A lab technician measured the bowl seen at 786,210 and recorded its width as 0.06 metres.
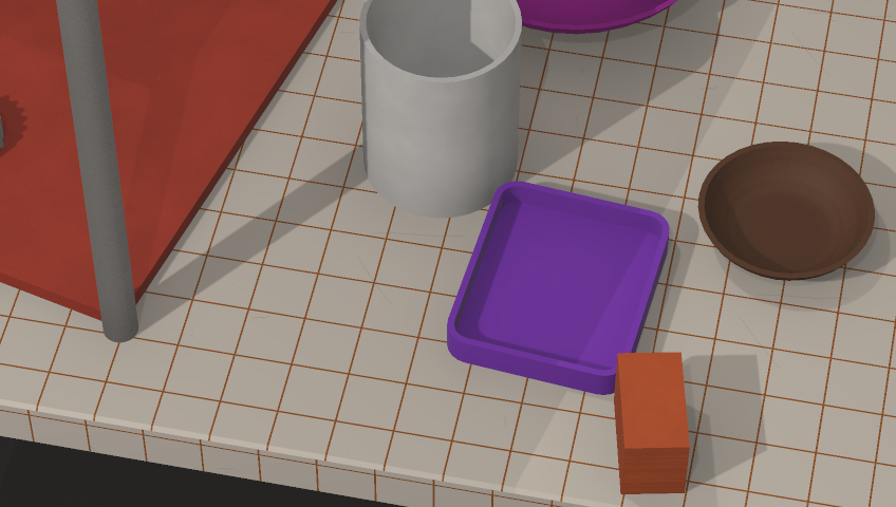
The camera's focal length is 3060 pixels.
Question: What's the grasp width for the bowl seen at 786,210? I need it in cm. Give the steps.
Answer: Actual size ~ 6.0 cm (given)
There's nothing to calculate: the width is 6.0 cm.
